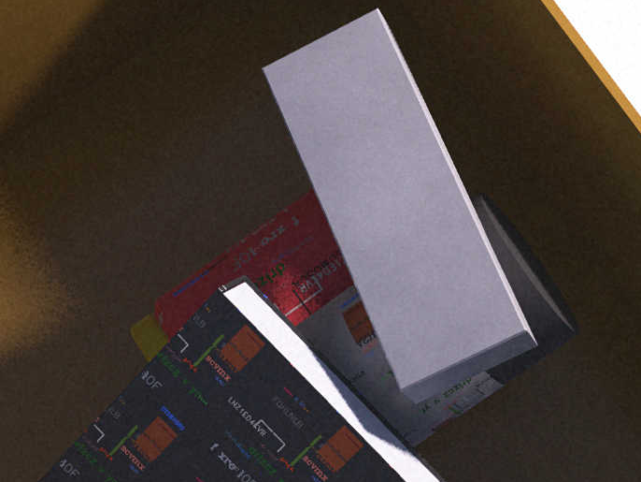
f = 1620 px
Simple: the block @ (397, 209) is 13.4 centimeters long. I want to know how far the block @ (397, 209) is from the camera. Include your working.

True size = 13.4 cm (as stated)
Opposite edges: (317, 39), (472, 376)
Size in pixels = √((472 − 317)² + (376 − 39)²) = 371 px
Distance from the camera = focal length × true size / size in pixels = 1620 × 13.4 / 371 = 58.5 cm
